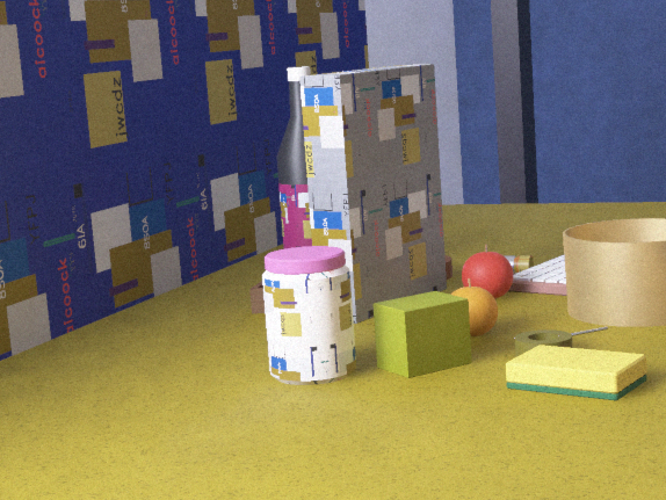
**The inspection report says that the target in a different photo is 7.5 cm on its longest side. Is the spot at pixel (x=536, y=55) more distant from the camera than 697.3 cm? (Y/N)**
N

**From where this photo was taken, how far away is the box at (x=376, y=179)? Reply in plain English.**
Maybe 156.3 cm.

